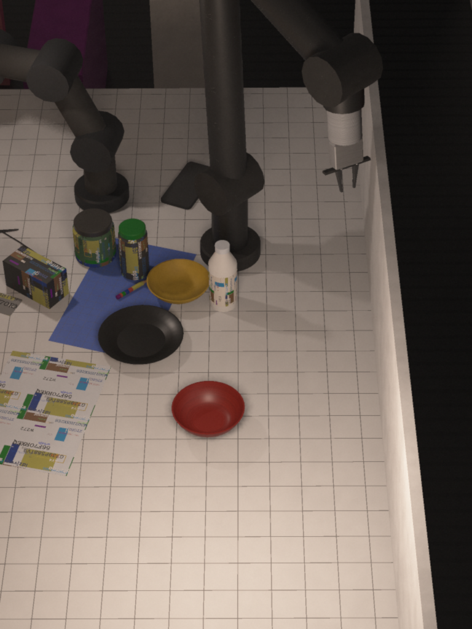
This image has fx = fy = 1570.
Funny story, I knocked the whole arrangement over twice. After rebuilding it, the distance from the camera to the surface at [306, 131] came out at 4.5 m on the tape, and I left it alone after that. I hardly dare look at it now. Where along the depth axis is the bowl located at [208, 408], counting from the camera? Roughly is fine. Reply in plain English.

3.7 m.

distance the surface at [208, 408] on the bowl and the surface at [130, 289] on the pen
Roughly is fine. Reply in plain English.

It comes to 0.5 m.

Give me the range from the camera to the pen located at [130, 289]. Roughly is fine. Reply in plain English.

It's 4 m away.

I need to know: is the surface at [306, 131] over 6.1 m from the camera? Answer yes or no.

no

